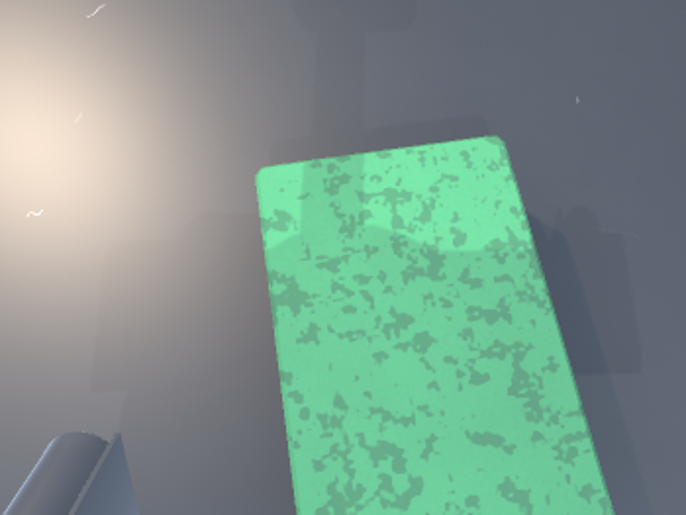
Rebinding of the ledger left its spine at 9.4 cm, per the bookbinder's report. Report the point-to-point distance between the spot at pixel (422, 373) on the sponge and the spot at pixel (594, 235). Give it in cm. 8 cm
